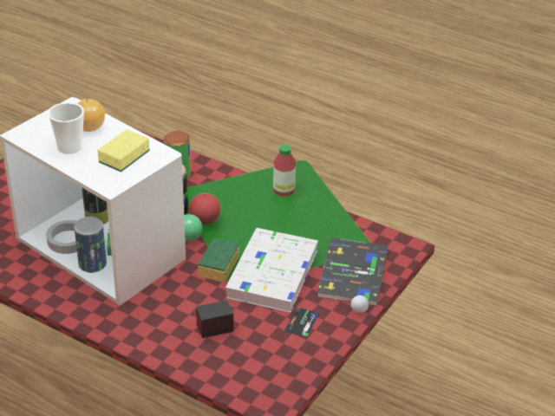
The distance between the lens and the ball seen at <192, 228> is 2.74m.
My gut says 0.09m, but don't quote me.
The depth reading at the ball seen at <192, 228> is 2.74m.
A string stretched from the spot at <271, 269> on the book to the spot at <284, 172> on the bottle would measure 0.33m.
